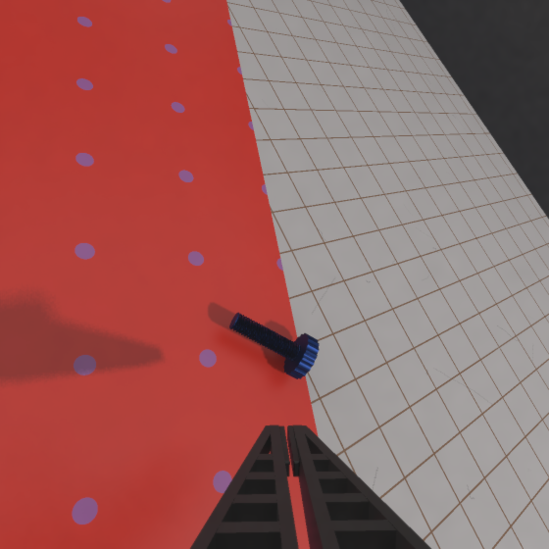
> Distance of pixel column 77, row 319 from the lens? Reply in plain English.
Its depth is about 15.5 cm.
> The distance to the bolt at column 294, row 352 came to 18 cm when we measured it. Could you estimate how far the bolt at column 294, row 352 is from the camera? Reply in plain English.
18 cm from the camera.
